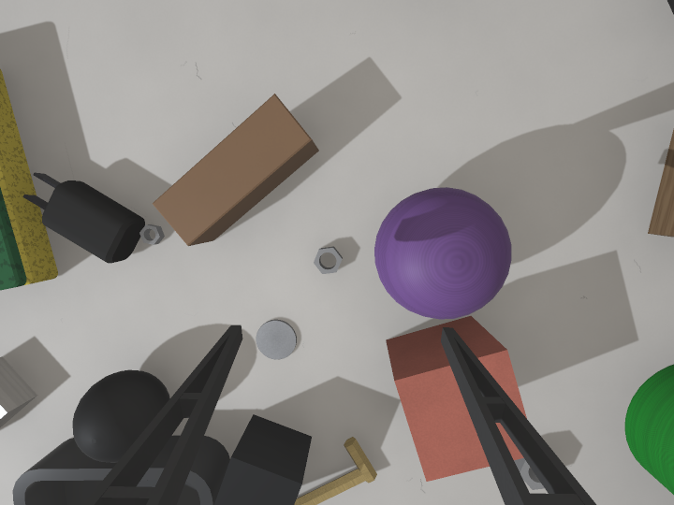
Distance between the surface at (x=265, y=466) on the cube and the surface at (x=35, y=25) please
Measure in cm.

24.9 cm

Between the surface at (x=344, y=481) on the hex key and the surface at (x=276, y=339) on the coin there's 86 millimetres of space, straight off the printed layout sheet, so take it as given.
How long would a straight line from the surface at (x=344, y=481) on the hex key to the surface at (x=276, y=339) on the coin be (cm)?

8.6 cm

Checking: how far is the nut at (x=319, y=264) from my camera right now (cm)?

18.1 cm

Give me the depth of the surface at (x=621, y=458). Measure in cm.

19.1 cm

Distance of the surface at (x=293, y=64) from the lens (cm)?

17.7 cm

